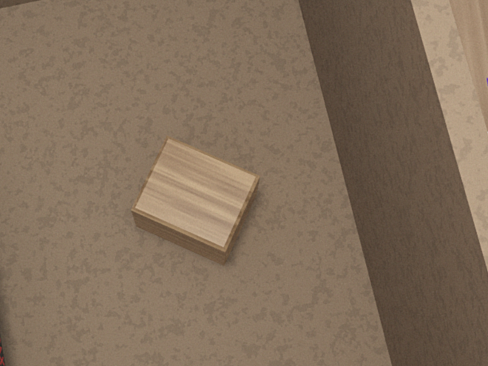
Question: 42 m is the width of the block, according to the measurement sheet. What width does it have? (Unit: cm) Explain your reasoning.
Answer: 42 m can't be right, so I'll go by the picture.
Distance from the camera ≈ 41.9 cm
Edge pixels: (147, 178), (243, 221)
Size in the image = √((243 − 147)² + (221 − 178)²) = 105 px
Focal length ≈ 1070 px
Actual size = distance from the camera × size in the image / focal length = 41.9 × 105 / 1070 = 4.1 cm
